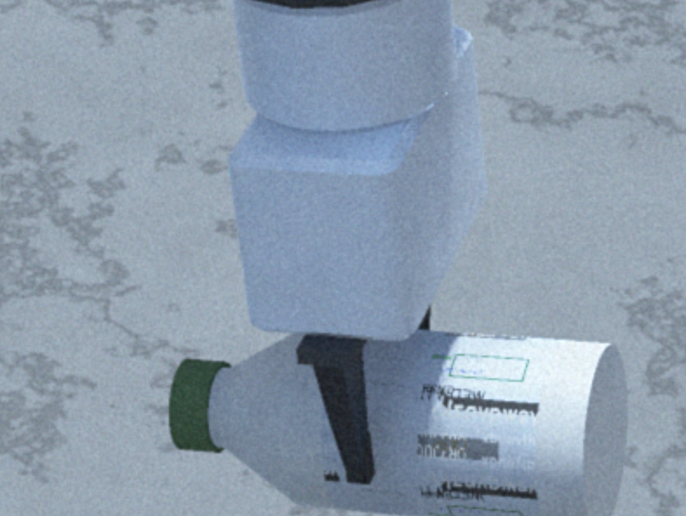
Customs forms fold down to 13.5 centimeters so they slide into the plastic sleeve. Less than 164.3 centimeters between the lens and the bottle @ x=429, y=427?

Yes

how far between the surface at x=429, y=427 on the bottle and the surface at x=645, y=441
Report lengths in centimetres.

32.1 centimeters

